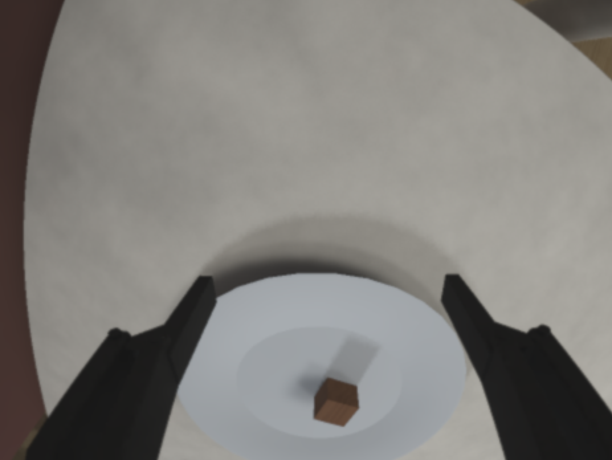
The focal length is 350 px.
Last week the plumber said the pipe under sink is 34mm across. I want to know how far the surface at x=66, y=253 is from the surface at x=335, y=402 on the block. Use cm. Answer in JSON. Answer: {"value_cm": 26.3}
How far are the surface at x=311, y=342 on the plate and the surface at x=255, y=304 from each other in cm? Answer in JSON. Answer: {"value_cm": 5.9}
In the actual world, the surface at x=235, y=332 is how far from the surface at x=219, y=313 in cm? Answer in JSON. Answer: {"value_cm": 2.3}
